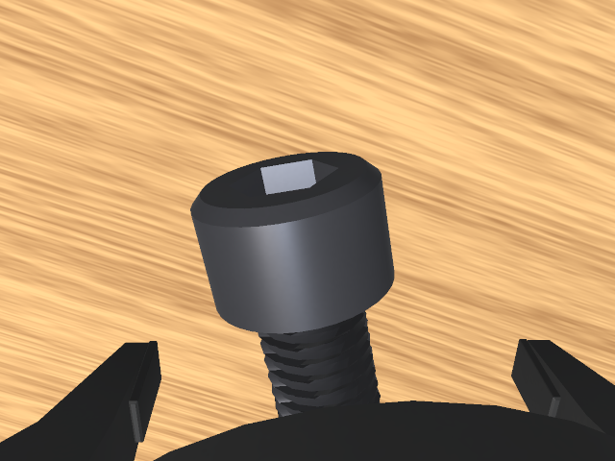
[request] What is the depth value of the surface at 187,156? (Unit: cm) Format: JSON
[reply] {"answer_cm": 10.9}
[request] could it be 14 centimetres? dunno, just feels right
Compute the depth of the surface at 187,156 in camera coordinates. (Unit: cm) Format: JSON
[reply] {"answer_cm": 10.9}
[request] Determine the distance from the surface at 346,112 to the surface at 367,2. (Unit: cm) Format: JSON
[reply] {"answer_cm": 1.9}
